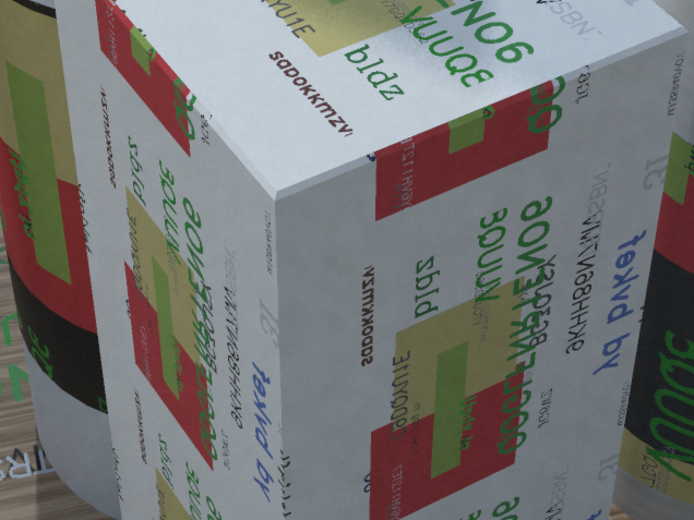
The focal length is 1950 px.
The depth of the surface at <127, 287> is 34.1 cm.
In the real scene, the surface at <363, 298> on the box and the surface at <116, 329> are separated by 8.5 cm, point to point.
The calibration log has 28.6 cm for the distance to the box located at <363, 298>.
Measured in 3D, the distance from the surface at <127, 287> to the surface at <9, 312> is 18.6 cm.
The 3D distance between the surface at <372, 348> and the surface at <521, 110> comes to 4.4 cm.
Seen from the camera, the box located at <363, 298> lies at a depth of 28.6 cm.
